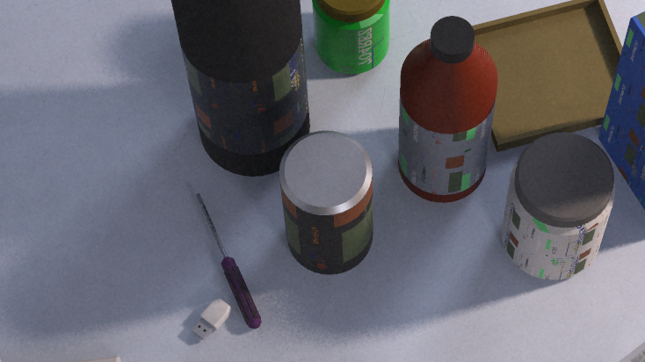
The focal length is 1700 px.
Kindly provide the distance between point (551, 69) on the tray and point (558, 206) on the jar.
0.201m
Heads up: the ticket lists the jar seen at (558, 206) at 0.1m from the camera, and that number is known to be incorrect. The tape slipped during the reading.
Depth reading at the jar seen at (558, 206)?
1.194m
